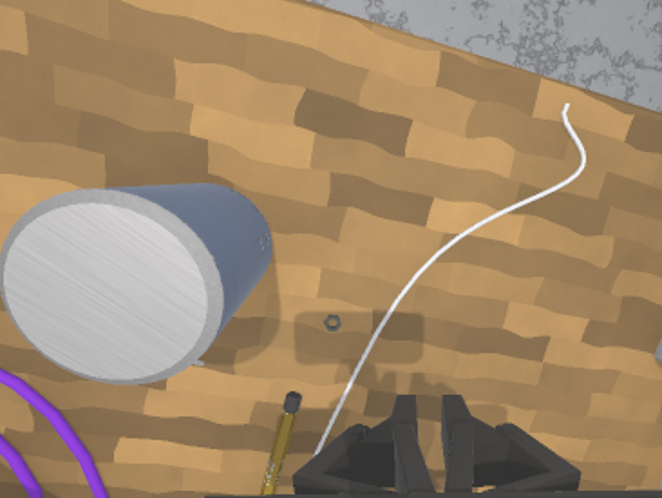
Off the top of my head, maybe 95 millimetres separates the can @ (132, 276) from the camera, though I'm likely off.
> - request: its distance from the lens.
149 millimetres
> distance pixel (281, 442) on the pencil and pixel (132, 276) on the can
181 millimetres
